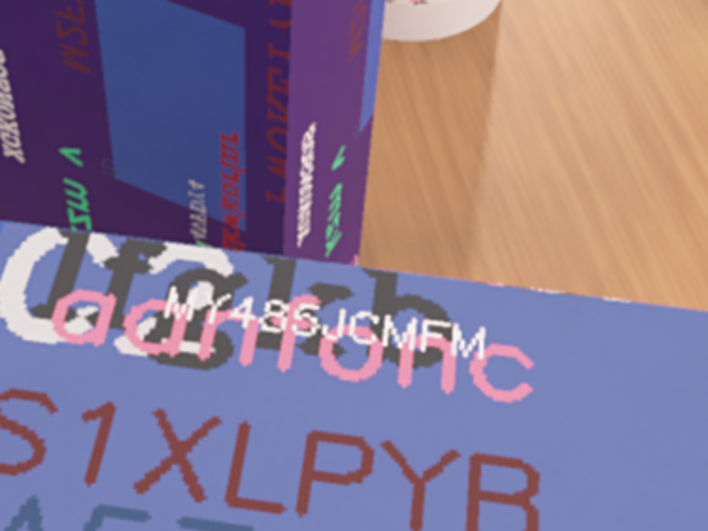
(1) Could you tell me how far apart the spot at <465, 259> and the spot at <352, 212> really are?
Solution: 97 mm
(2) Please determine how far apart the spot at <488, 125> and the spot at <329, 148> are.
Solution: 165 mm
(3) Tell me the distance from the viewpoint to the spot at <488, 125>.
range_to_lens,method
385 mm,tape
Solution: 385 mm
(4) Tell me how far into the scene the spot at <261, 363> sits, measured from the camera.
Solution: 118 mm
